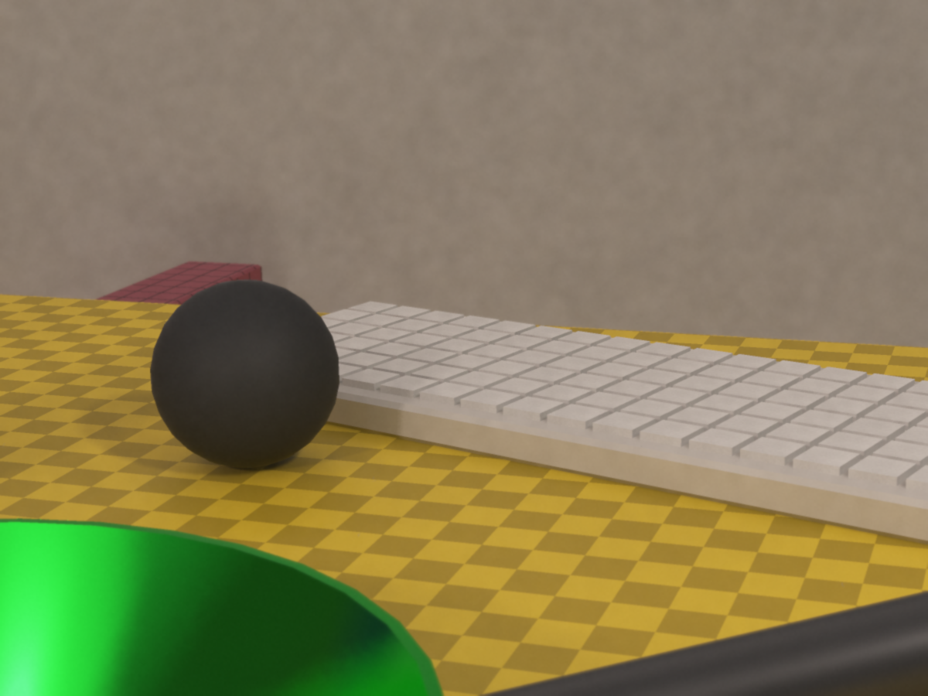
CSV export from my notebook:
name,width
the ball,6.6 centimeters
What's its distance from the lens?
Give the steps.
True size = 6.6 cm (your figure)
Opposite edges: (150, 374), (339, 374)
Apparent size = 339 - 150 = 189 px
Focal length: about 1680 px
Distance from the camera = focal length * true size / apparent size = 1680 * 6.6 / 189 = 58.7 cm
